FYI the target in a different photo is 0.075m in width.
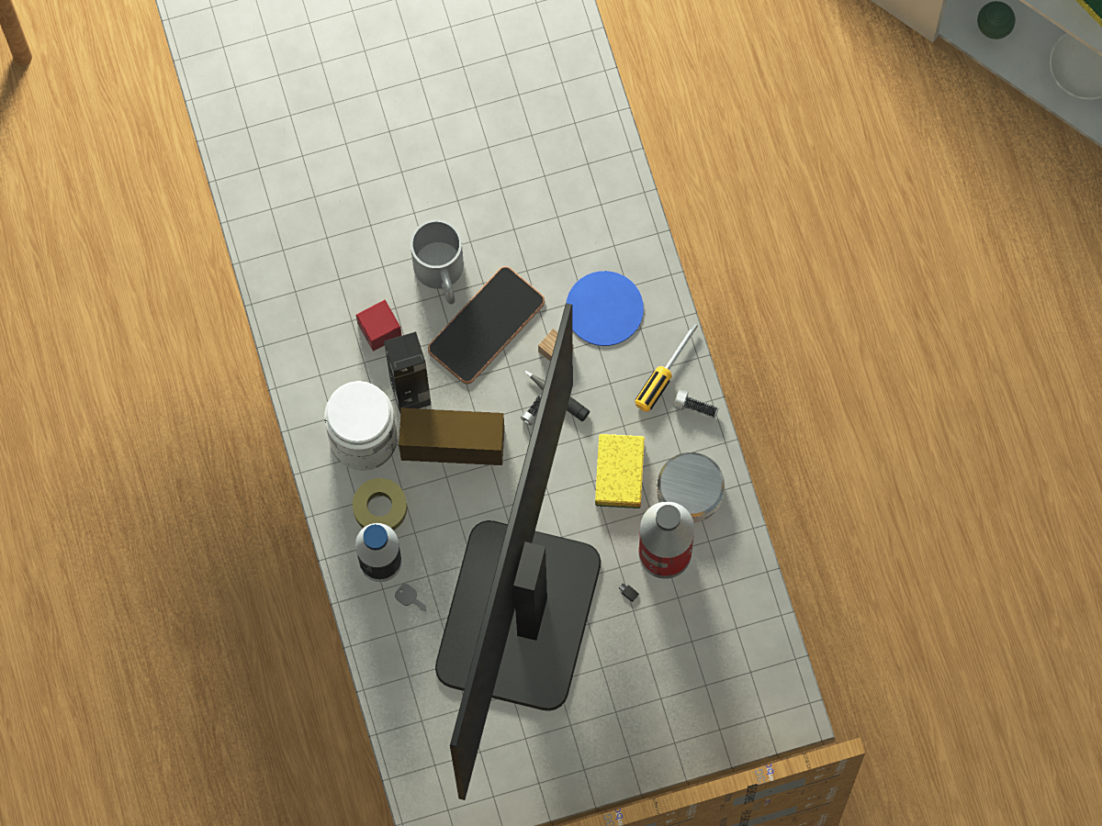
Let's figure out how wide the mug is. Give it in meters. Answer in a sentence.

It measures about 0.06m.

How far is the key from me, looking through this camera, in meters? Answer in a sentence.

The depth is 4.82m.

